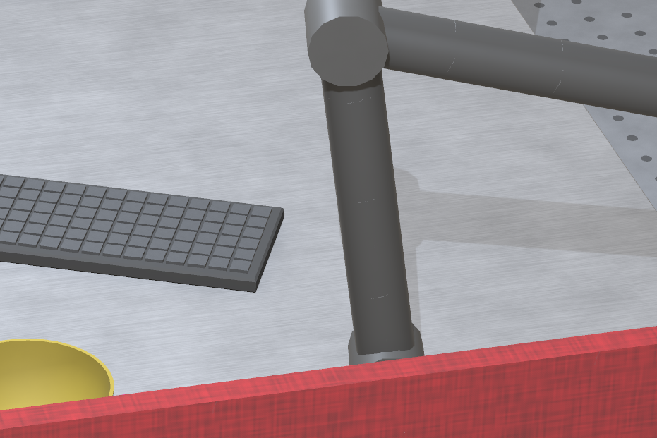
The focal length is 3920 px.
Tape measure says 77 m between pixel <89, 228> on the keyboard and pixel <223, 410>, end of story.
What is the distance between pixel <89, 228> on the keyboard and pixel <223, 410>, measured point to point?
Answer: About 1.12 m, going by the photo. Is 77 m a typo?
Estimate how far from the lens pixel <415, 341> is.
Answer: Approx. 3.12 m.
